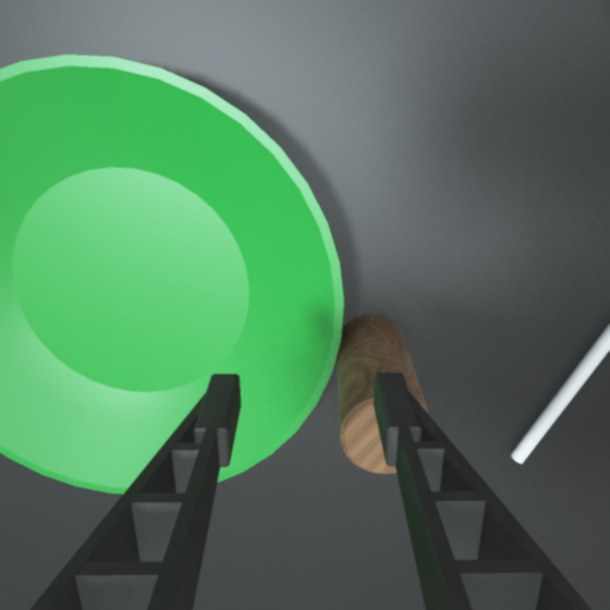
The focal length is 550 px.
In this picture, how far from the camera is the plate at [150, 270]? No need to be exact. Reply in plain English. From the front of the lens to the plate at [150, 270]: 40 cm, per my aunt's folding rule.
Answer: The distance from the camera to the plate at [150, 270] is 40 cm.
